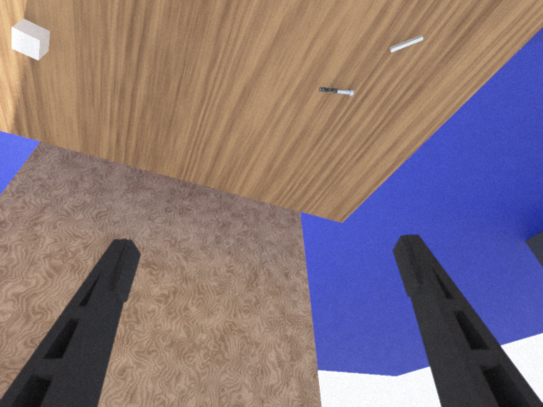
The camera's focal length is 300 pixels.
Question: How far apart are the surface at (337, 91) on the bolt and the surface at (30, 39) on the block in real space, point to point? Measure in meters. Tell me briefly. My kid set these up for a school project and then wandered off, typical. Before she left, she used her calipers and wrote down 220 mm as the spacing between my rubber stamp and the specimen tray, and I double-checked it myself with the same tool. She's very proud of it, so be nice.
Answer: ~0.345 m

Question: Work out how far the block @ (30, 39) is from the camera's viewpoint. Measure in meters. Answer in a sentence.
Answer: The depth is 0.316 m.

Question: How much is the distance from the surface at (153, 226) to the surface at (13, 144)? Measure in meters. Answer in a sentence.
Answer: It's about 1.134 m.

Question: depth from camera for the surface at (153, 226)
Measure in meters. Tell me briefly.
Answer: Maybe 0.629 m.

